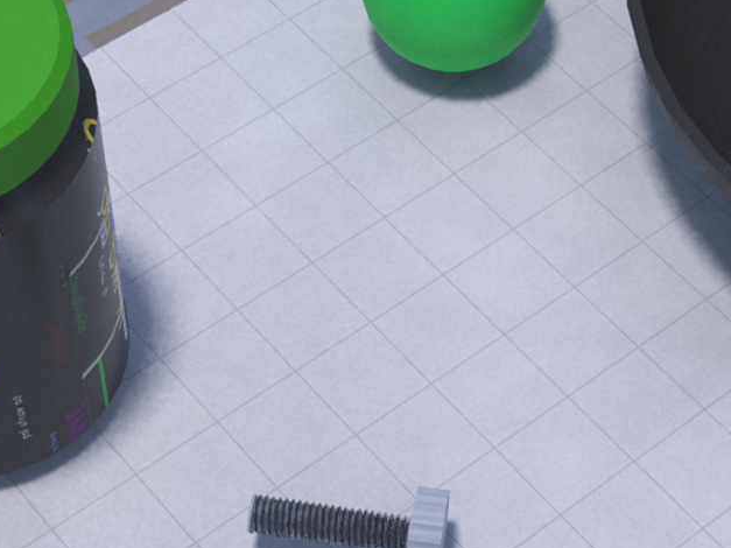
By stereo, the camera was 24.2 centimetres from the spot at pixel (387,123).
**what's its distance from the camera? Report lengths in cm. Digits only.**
24.2

